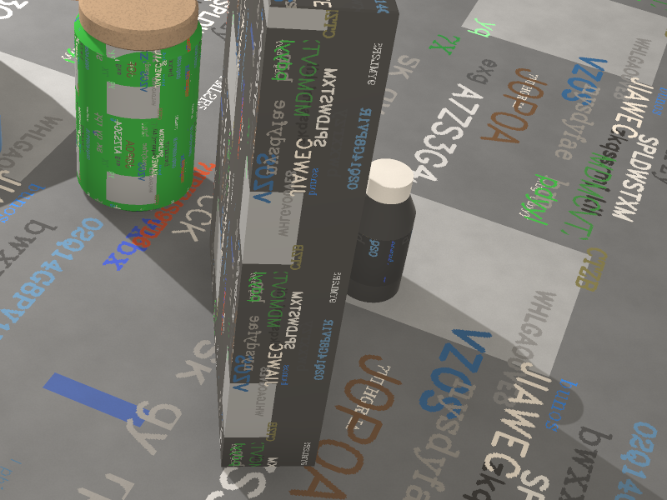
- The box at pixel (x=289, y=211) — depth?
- Approx. 54.6 cm
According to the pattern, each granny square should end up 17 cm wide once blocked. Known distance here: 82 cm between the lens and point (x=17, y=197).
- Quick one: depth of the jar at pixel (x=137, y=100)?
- Approx. 75.5 cm
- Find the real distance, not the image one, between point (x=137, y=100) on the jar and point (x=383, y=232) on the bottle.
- Approx. 17.9 cm
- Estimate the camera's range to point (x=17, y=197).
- 82 cm
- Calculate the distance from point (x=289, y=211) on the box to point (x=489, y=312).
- Approx. 28.4 cm
